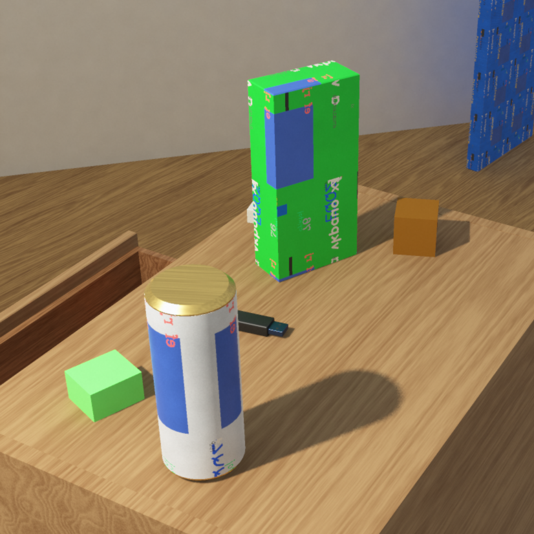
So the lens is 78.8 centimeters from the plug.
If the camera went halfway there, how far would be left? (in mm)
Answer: 394 millimeters
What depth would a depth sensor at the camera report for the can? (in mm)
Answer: about 605 millimeters
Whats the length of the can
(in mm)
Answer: about 139 millimeters
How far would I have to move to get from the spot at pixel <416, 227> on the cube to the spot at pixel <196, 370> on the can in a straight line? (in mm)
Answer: about 328 millimeters
